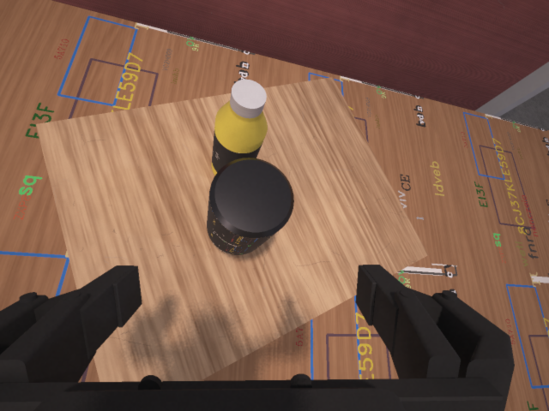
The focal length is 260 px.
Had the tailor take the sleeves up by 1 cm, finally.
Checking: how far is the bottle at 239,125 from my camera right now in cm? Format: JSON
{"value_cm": 23.4}
